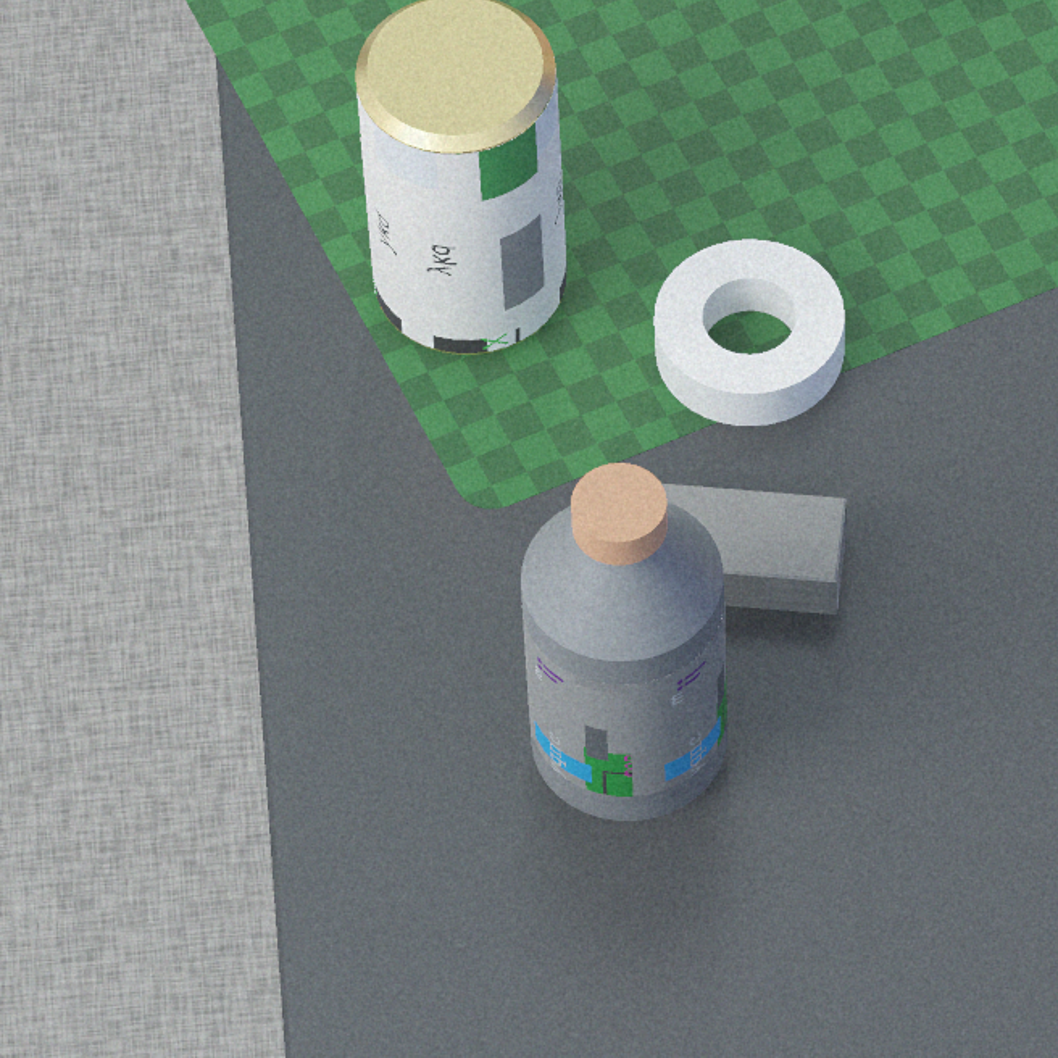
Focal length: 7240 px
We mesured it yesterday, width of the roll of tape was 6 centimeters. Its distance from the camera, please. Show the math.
Real size = 6.0 cm (from the question)
Opposite edges: (655, 333), (844, 333)
Apparent size = 844 - 655 = 189 px
Distance = focal length * real size / apparent size = 7240 * 6.0 / 189 = 229.8 cm
